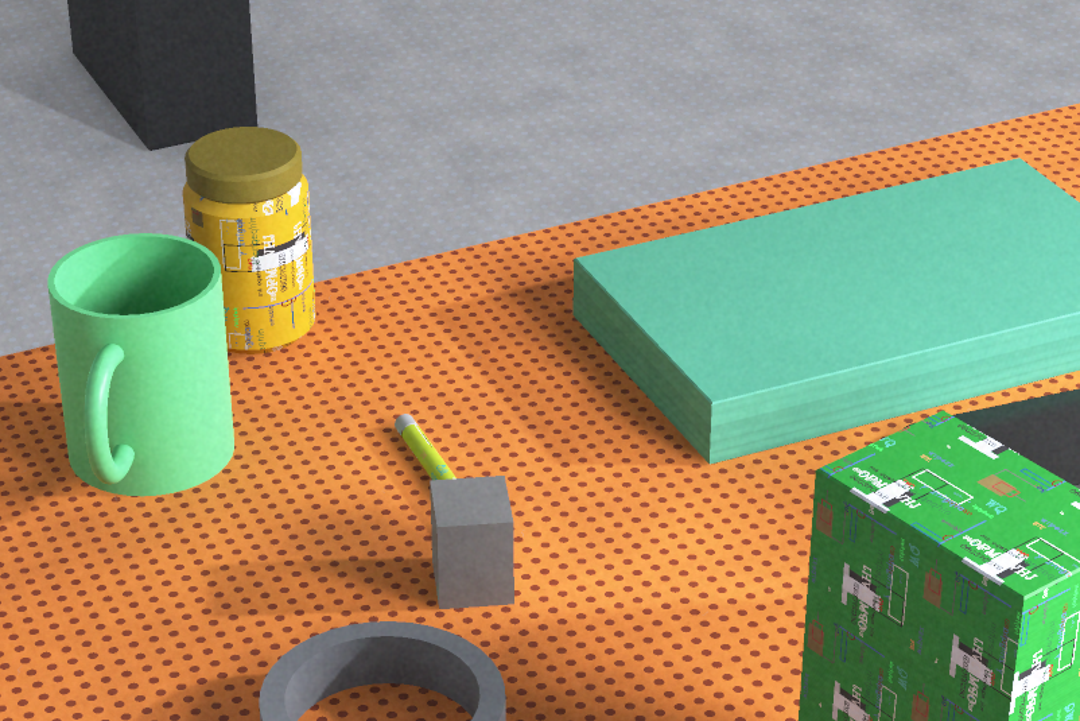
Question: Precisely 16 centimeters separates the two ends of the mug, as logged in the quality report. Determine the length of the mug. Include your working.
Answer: True size = 16.0 cm (your figure)
There's nothing to calculate: the length is 16.0 cm.
